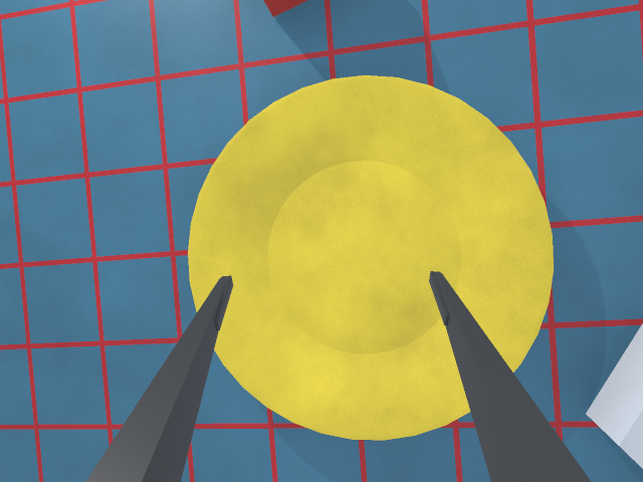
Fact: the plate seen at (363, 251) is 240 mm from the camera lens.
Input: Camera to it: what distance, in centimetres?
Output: 24 centimetres.
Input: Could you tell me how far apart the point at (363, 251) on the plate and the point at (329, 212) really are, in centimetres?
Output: 3.2 centimetres.
